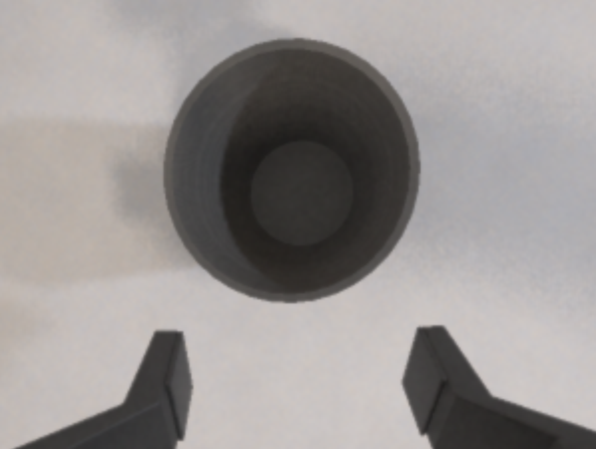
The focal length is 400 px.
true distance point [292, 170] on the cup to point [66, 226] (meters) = 0.13
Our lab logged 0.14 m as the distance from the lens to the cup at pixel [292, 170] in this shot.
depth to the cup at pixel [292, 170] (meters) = 0.14
